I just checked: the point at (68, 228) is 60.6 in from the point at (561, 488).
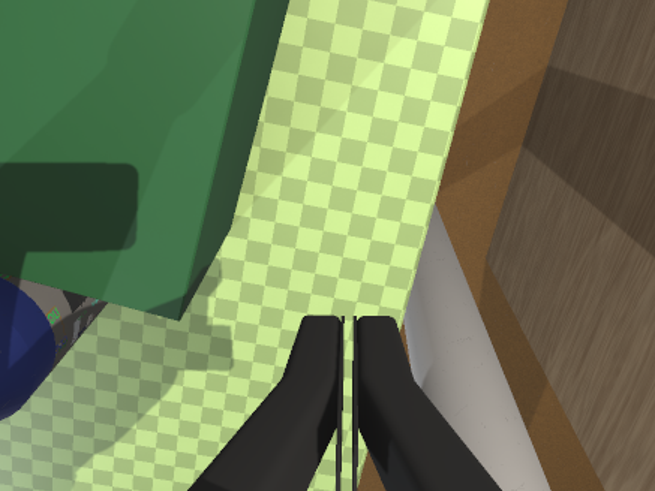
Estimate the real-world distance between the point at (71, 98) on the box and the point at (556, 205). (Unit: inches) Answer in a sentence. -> From the point at (71, 98) on the box to the point at (556, 205) it is 31.5 in.
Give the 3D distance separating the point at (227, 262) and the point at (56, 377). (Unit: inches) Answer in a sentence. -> The segment joining the point at (227, 262) and the point at (56, 377) has a length of 5.8 in.
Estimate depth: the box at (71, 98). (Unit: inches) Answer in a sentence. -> The camera sees the box at (71, 98) at a depth of 7.3 in.
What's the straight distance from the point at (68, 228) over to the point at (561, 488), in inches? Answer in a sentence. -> The segment joining the point at (68, 228) and the point at (561, 488) has a length of 60.6 in.
